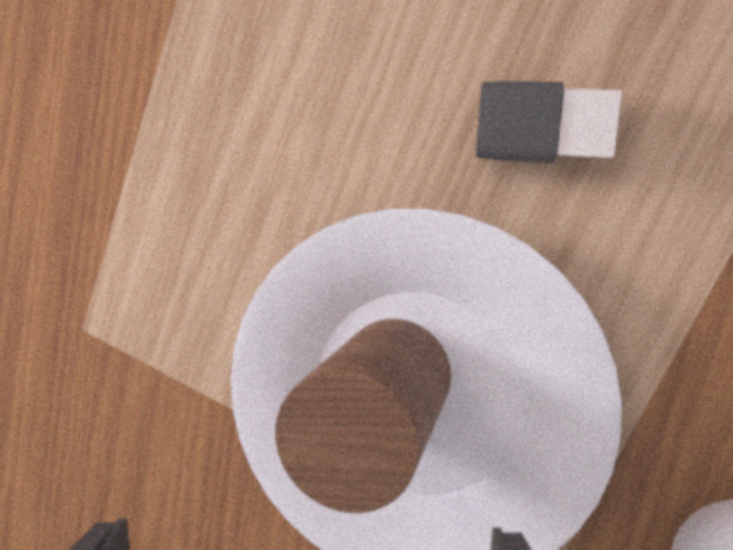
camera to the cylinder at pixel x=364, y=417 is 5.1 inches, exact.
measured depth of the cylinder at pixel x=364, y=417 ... 5.1 inches.
